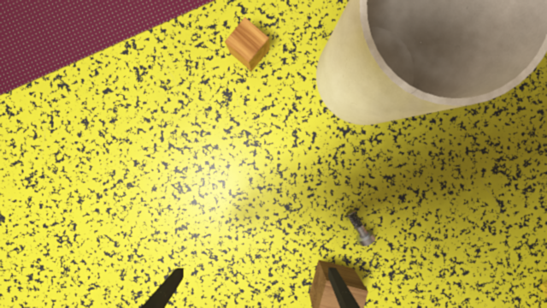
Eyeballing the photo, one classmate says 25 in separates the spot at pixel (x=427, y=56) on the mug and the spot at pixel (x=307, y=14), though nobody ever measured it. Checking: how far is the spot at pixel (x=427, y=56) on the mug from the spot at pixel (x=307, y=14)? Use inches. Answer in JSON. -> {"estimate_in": 3.9}
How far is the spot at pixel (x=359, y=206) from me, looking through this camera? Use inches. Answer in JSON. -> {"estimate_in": 8}
